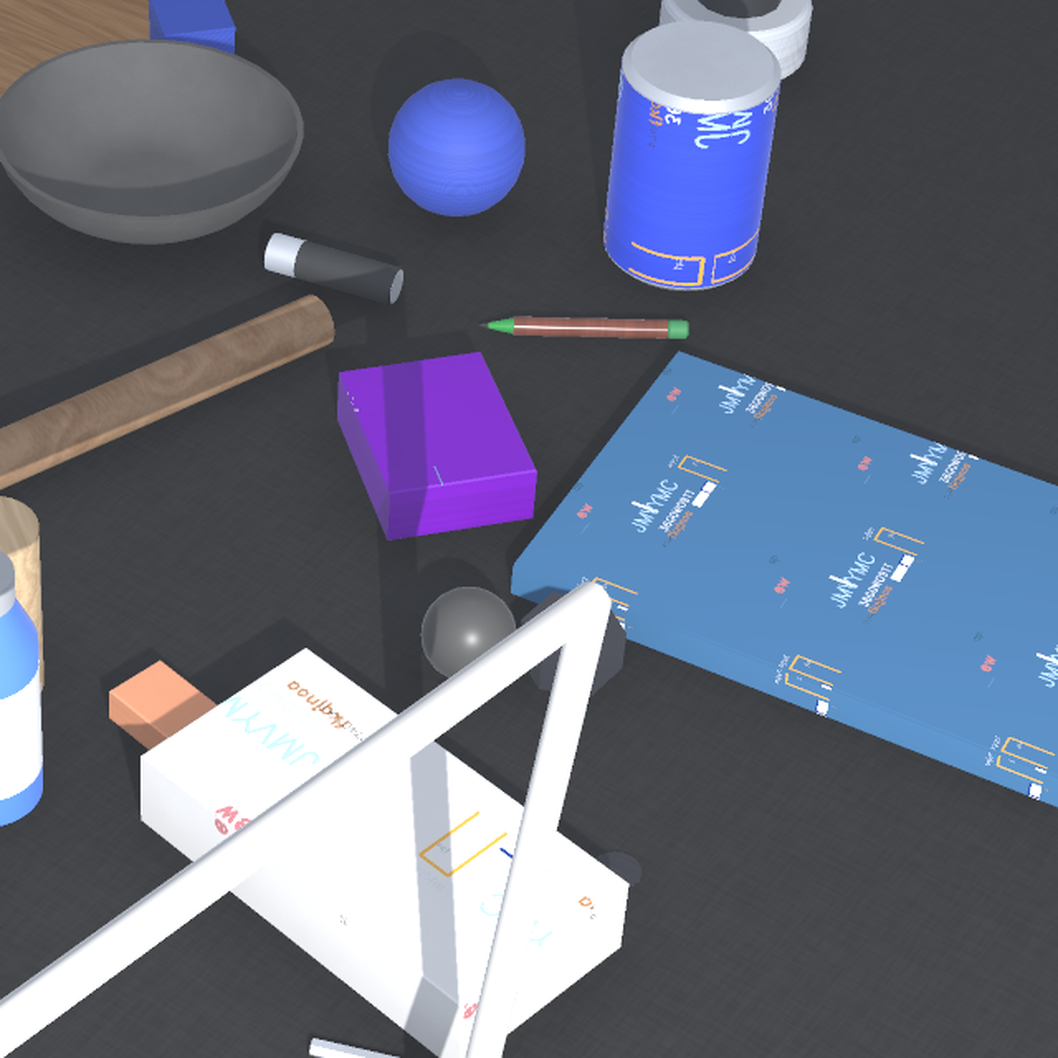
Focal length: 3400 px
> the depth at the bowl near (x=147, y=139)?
6 feet
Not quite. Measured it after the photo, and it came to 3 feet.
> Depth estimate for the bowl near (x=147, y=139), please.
3 feet
